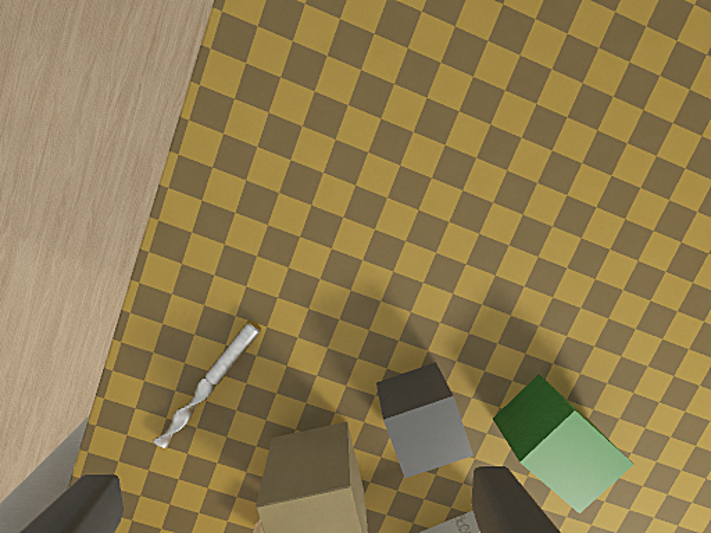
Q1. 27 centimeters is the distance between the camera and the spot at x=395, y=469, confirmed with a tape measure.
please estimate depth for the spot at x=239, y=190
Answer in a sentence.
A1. The range from the camera to the spot at x=239, y=190 is 23.3 centimeters.

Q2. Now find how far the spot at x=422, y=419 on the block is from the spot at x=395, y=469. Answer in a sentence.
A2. The vector from the spot at x=422, y=419 on the block to the spot at x=395, y=469 has a length of 6.8 centimeters.

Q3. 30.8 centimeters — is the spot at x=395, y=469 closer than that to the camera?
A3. yes

